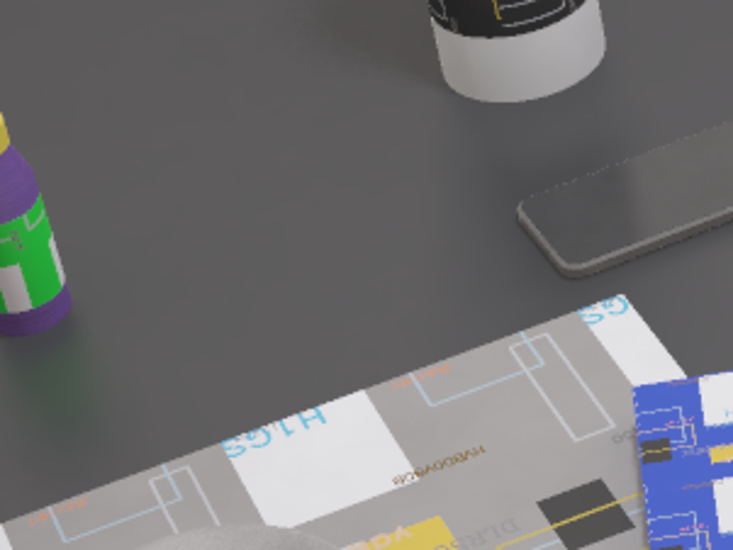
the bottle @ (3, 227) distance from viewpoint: 1.7 m
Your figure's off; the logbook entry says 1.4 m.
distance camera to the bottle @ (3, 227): 1.4 m
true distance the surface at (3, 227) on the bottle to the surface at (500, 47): 0.24 m
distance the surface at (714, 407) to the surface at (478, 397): 0.1 m
